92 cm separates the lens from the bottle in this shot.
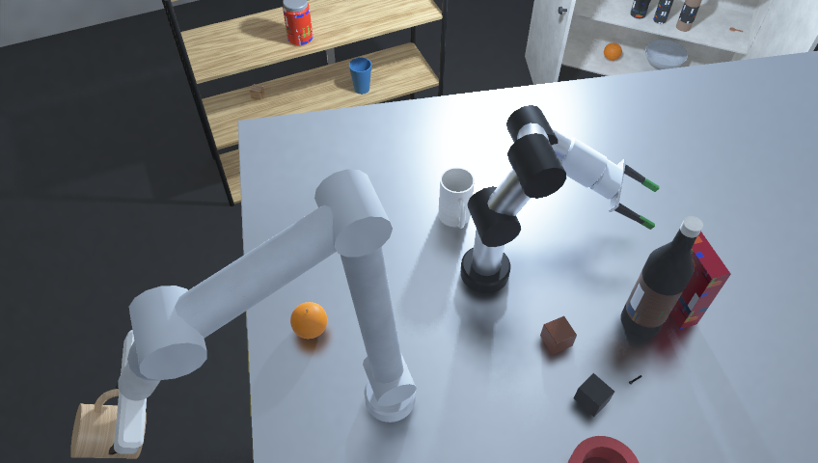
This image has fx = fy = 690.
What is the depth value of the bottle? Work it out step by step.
Depth ≈ 92.0 cm (as stated)
There's nothing to calculate: the depth is 92.0 cm.
